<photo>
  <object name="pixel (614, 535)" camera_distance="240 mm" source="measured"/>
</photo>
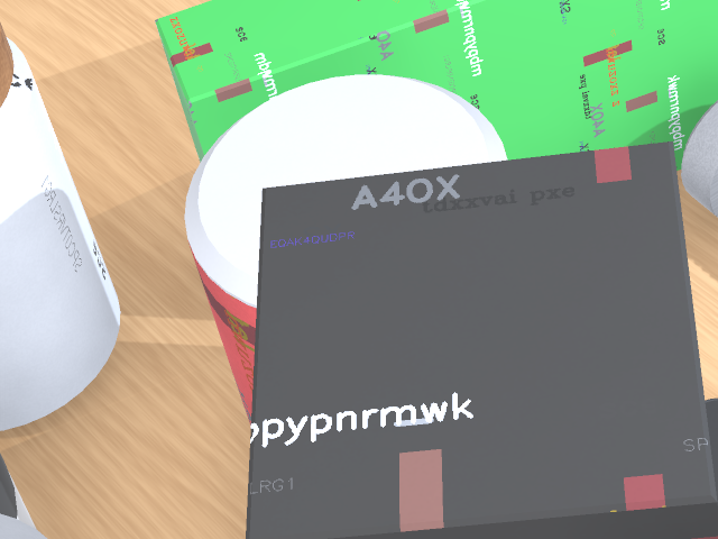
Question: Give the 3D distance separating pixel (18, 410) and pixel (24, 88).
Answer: 68 mm.

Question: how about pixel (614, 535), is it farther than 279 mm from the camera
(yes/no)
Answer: No.

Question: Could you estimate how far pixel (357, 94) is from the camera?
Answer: 378 mm.

